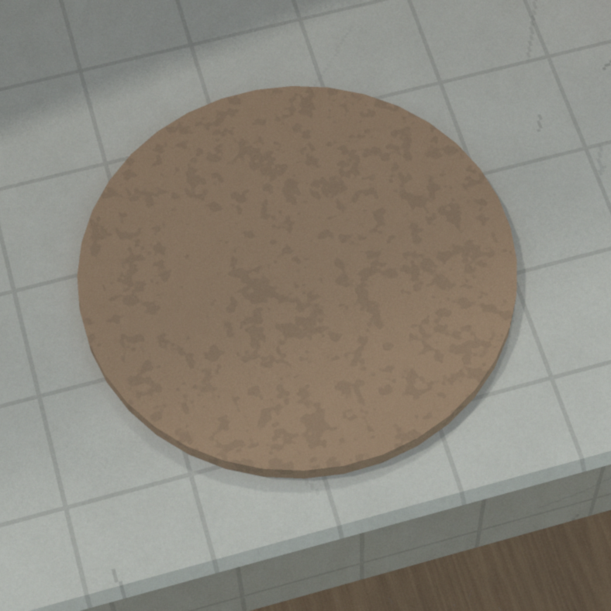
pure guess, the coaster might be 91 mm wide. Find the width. 89 mm.
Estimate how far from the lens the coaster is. 398 mm.
